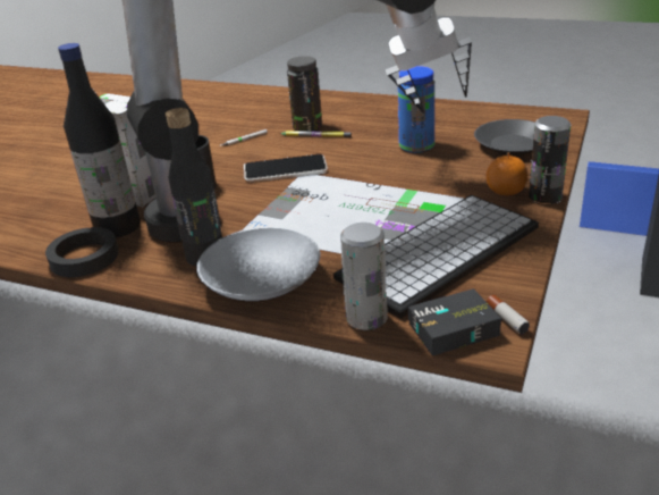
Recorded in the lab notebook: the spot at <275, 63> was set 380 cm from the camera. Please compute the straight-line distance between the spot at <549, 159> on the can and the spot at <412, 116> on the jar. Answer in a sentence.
I get 23.5 cm.
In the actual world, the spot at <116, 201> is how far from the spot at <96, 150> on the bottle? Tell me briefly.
7.3 cm
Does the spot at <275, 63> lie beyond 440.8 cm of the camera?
no
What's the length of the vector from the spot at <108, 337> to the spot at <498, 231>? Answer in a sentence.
I get 136.8 cm.
